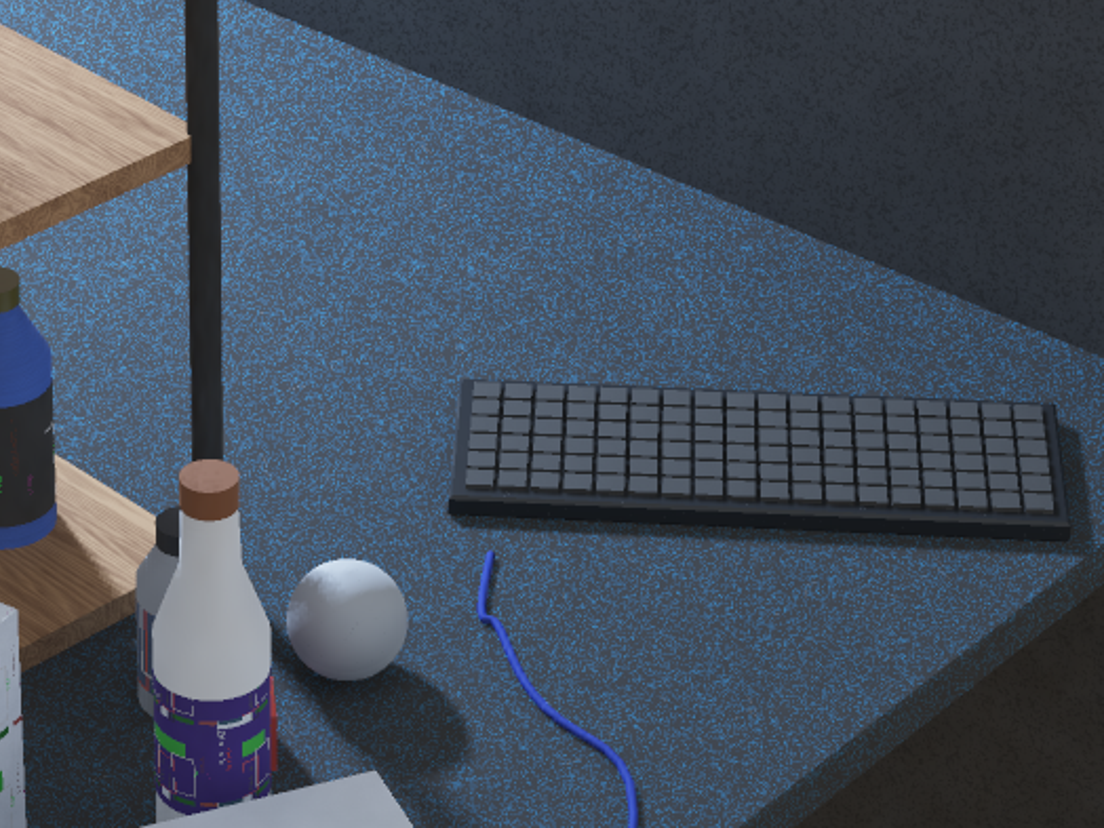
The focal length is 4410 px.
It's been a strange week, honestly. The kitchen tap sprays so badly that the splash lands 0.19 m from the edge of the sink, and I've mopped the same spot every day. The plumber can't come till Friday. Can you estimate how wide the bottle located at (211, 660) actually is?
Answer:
0.06 m
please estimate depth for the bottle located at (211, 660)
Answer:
2.21 m
